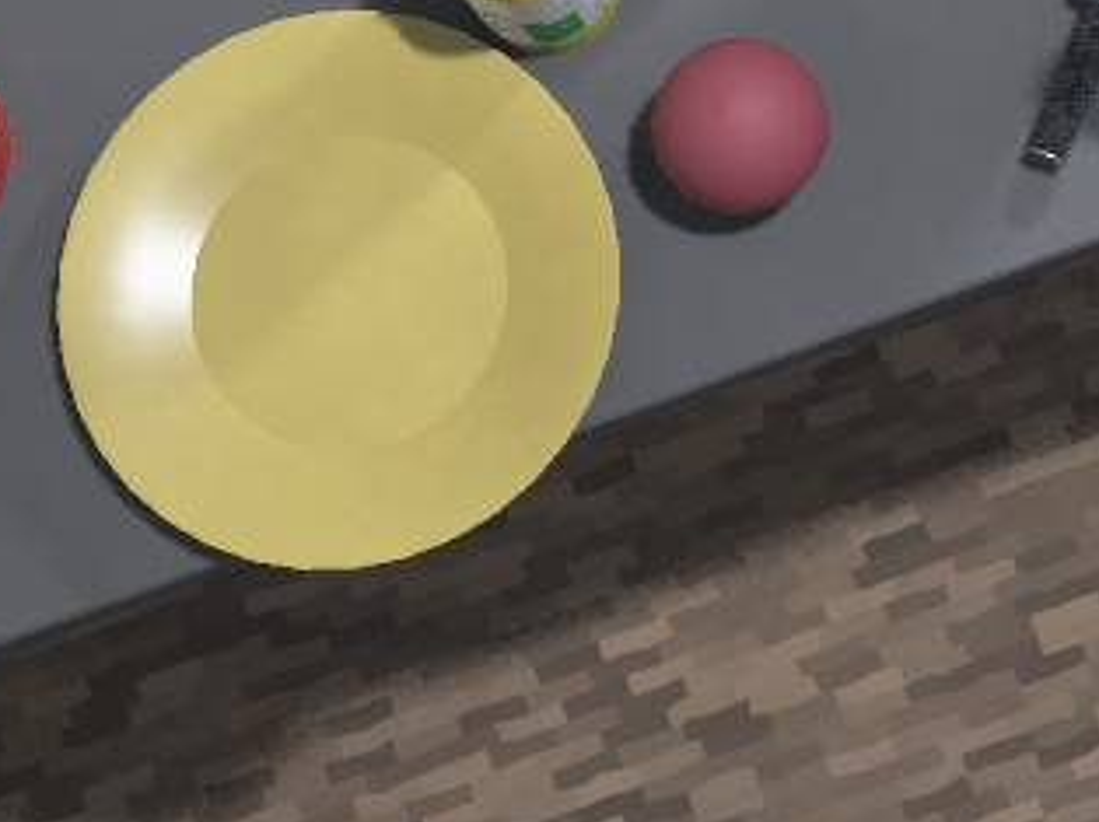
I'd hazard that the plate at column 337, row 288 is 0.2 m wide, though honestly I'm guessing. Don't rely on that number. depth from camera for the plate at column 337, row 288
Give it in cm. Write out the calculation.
True span: about 21.3 cm
Edges: (61, 290), (617, 290)
Span in pixels = 617 - 61 = 556 px
Focal length: about 3140 px
Depth = focal length * true span / span in pixels = 3140 * 21.3 / 556 = 120.3 cm
